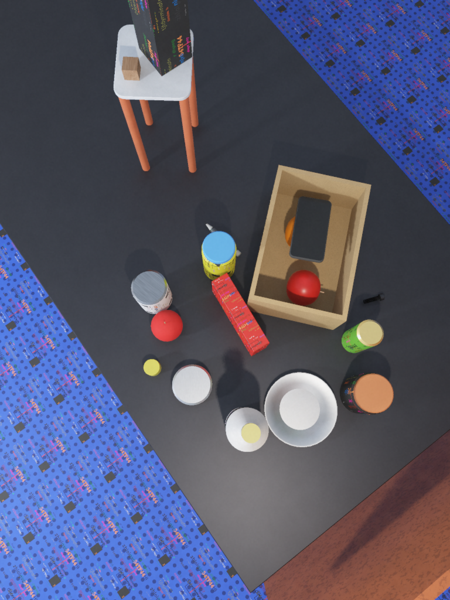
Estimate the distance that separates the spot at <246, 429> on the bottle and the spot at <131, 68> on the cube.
64.5 cm
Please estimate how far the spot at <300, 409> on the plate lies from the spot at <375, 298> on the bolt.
29.9 cm
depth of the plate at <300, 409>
105.6 cm
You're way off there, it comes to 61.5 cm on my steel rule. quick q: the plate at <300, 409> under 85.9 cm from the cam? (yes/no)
yes
